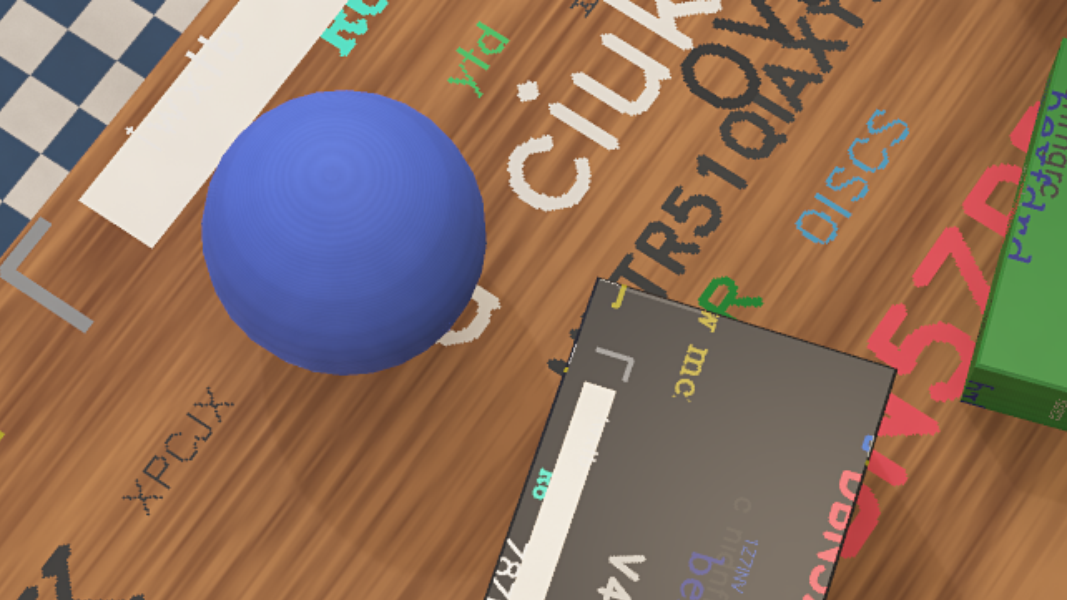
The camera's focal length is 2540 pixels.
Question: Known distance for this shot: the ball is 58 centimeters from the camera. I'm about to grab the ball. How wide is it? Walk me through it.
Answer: Depth = 58.0 cm (your figure)
Edges: (202, 243), (484, 222)
Size in pixels = √((484 − 202)² + (243 − 222)²) = 283 px
Actual size = depth × size in pixels ÷ focal length = 58.0 × 283 ÷ 2540 = 6.5 cm
